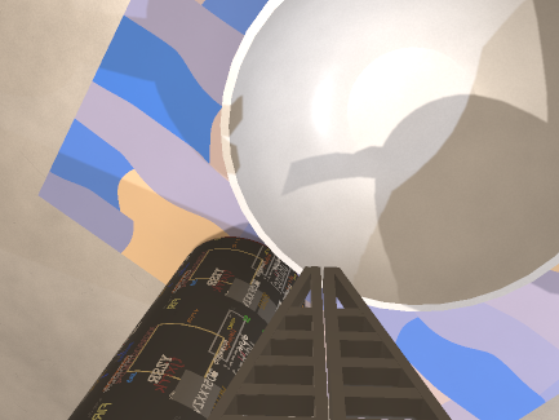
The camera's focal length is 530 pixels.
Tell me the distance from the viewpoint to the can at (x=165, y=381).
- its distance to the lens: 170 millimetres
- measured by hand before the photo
170 millimetres
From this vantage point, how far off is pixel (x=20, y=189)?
around 276 millimetres
